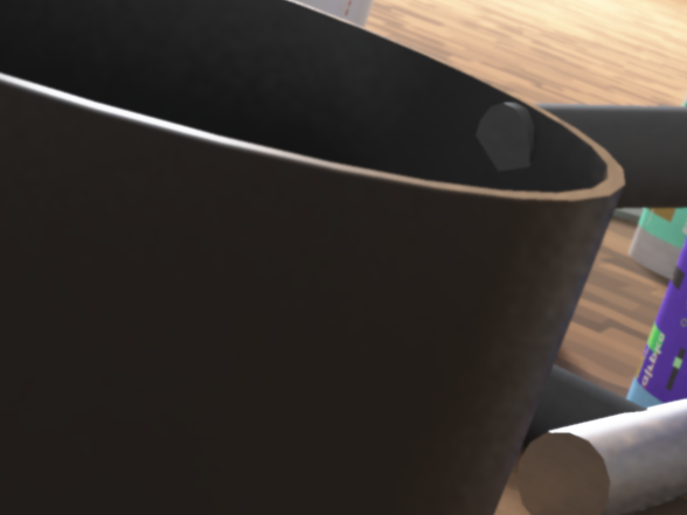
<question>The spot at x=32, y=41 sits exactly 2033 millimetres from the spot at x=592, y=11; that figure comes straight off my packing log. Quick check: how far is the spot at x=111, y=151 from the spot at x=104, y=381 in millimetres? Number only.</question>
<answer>32</answer>
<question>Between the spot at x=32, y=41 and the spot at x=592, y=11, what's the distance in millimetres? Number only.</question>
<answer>2033</answer>
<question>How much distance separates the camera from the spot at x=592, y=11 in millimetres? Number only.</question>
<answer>2424</answer>
